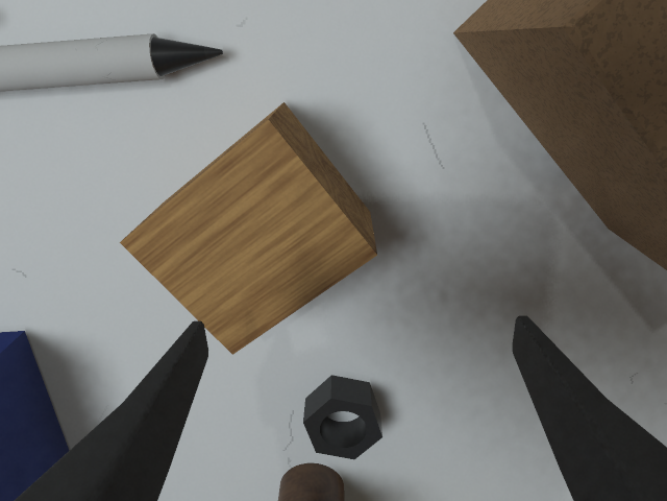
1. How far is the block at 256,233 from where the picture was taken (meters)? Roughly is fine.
About 0.13 metres from the camera.
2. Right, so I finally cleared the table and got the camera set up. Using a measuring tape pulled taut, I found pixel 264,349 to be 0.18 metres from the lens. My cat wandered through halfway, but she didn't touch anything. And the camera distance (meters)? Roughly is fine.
Using the given value, 0.18 metres.
